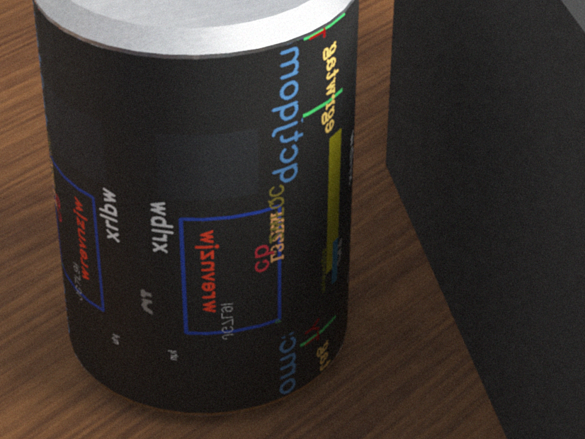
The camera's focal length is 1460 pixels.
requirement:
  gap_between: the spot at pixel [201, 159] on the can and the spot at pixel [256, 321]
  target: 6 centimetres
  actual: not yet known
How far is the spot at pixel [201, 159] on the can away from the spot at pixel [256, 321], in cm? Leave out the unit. 4.9
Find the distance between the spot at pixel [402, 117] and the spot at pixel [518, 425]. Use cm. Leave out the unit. 11.4
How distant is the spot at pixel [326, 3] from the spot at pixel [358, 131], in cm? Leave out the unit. 16.1
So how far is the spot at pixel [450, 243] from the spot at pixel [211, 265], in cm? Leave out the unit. 8.5
